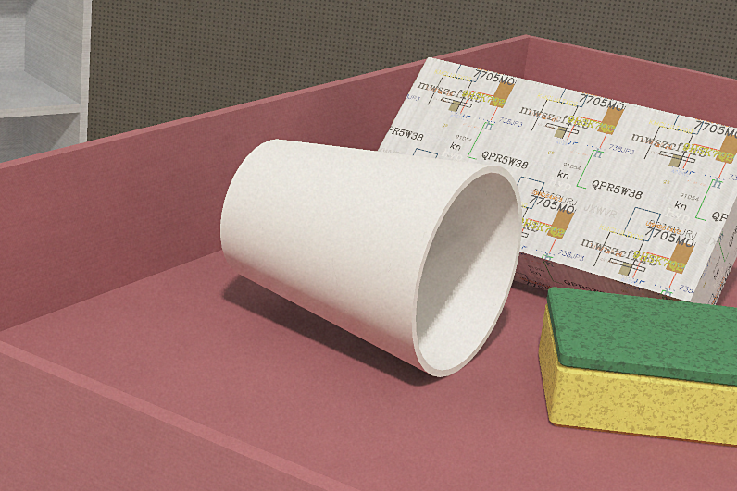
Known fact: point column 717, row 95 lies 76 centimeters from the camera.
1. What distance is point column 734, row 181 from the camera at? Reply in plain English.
Point column 734, row 181 is at a depth of 56.4 centimeters.
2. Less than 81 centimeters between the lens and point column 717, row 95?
Yes.
